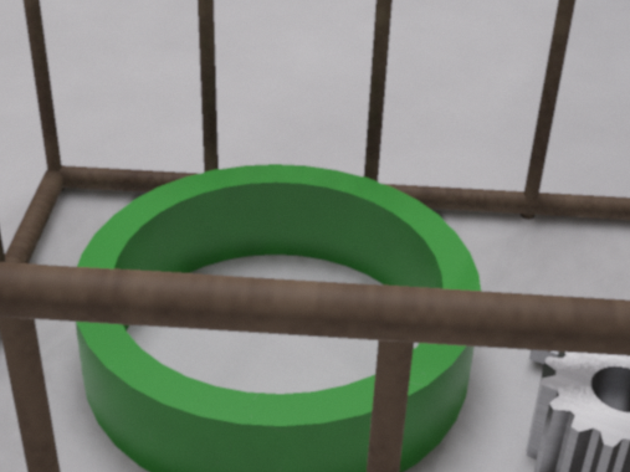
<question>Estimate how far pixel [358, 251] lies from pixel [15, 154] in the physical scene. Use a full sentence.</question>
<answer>The distance from pixel [15, 154] to pixel [358, 251] is 11.7 cm.</answer>
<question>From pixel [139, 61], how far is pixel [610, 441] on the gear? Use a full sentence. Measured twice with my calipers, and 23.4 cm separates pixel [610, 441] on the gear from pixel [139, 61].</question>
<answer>Going straight from pixel [610, 441] on the gear to pixel [139, 61] covers 23.4 cm.</answer>
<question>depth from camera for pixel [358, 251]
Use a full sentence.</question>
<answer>Relative to the camera, pixel [358, 251] sits at a depth of 28 cm.</answer>
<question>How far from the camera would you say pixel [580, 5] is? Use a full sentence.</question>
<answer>Relative to the camera, pixel [580, 5] sits at a depth of 42.8 cm.</answer>
